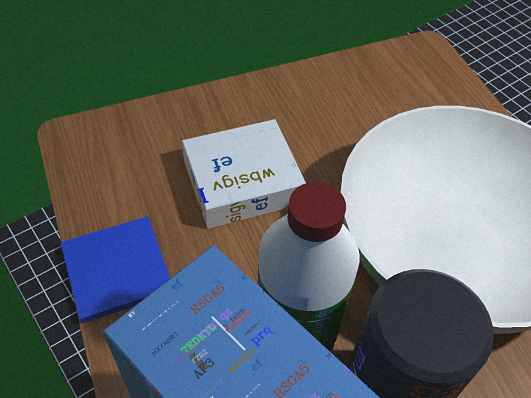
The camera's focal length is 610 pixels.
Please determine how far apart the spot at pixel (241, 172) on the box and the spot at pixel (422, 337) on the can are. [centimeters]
22.8cm
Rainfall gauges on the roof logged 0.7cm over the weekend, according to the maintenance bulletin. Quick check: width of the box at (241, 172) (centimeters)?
8.6cm
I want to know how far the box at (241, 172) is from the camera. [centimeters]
50cm
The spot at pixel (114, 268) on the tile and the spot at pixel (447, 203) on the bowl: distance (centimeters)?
27.7cm
